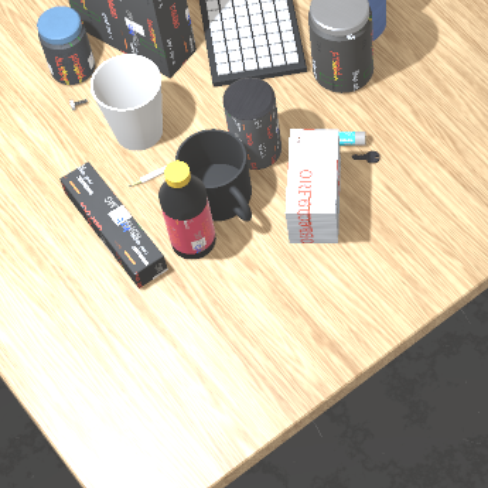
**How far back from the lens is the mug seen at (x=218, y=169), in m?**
1.88 meters

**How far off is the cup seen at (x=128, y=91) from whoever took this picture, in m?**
1.9 meters

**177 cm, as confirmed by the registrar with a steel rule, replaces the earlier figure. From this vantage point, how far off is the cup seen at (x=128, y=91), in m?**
1.77 meters

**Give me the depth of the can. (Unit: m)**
1.67 meters

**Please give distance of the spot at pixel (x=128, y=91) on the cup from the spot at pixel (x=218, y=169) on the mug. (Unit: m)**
0.15 meters

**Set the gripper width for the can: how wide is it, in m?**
0.06 meters

